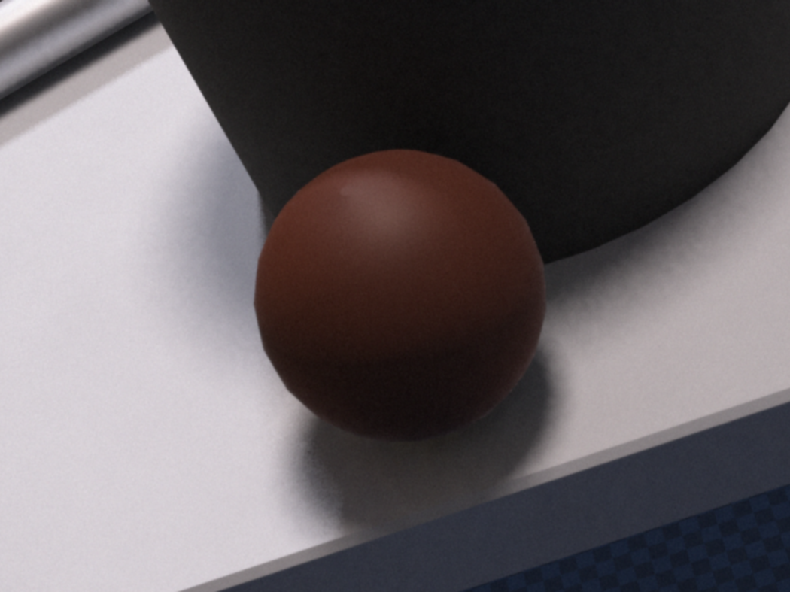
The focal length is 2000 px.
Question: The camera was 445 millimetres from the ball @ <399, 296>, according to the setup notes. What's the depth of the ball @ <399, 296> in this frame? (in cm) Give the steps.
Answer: Distance = 44.5 cm (from the question)
There's nothing to calculate: the depth is 44.5 cm.
